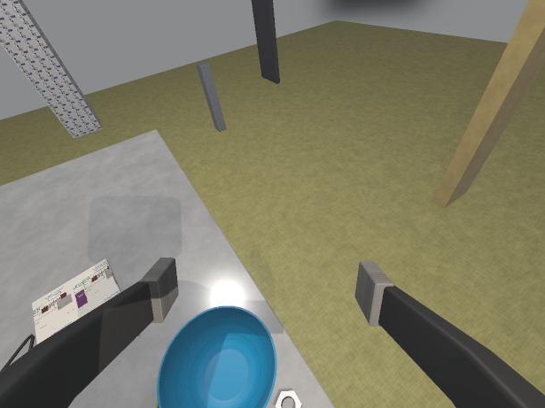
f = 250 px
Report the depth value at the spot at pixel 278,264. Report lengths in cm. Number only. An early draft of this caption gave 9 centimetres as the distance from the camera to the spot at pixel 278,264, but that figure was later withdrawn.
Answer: 132
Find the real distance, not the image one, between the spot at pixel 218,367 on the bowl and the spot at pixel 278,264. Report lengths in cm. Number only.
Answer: 93
